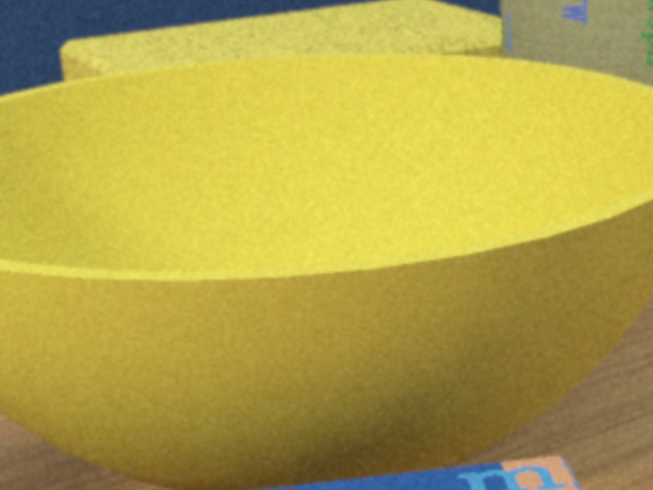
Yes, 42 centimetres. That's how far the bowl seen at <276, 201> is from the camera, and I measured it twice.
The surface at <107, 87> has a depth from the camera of 41 centimetres.
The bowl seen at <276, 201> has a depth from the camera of 42 centimetres.
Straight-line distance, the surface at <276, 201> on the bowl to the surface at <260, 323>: 16.4 centimetres.
